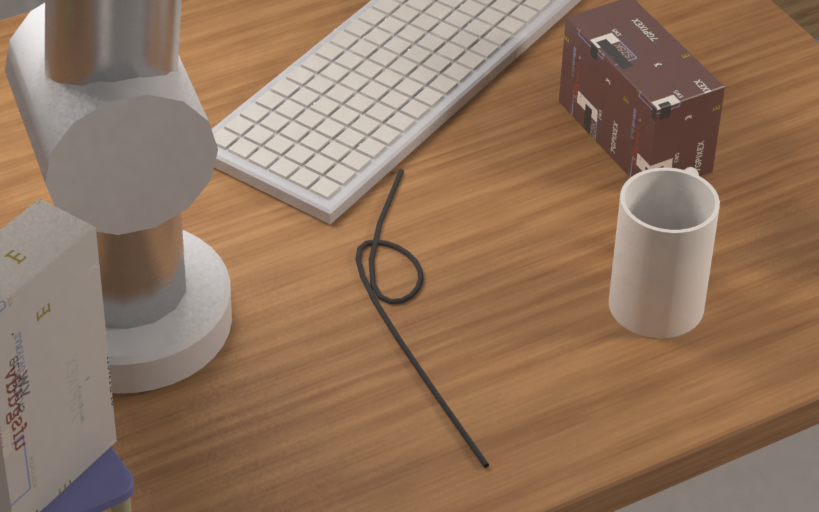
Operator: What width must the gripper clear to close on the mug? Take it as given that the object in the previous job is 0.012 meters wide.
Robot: approx. 0.07 meters
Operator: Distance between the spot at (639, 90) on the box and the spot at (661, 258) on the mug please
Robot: approx. 0.17 meters
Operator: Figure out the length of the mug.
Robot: approx. 0.12 meters
